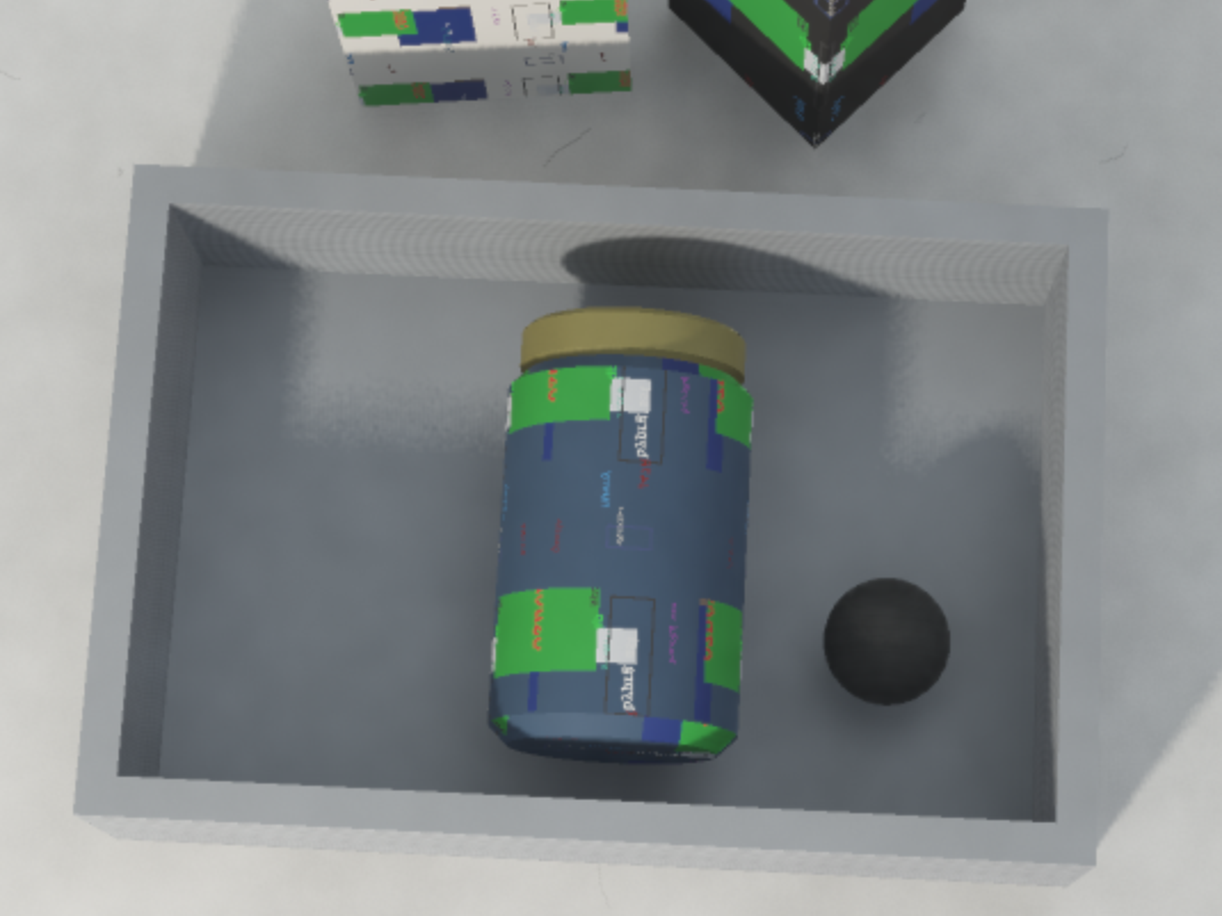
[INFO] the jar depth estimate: 954 millimeters.
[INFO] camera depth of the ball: 983 millimeters.
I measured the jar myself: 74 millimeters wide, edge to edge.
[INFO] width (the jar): 74 millimeters.
